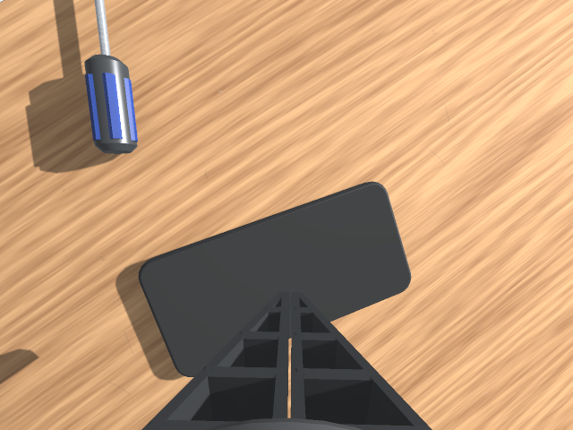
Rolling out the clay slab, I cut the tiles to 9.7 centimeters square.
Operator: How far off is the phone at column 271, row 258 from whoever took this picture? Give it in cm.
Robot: approximately 16.7 cm
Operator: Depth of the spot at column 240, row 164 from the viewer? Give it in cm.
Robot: approximately 16.9 cm
